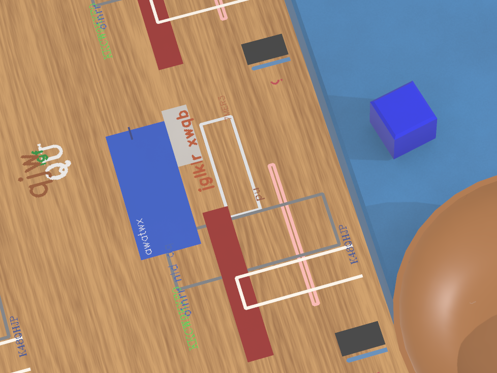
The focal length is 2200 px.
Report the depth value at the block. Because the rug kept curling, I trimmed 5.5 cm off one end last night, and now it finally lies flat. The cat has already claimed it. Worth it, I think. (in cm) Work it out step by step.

Real size: about 3.1 cm
Edges: (377, 133), (428, 106)
Size in pixels = sqrt((428 - 377)^2 + (133 - 106)^2) = 58 px
Depth = focal length * real size / size in pixels = 2200 * 3.1 / 58 = 117.6 cm
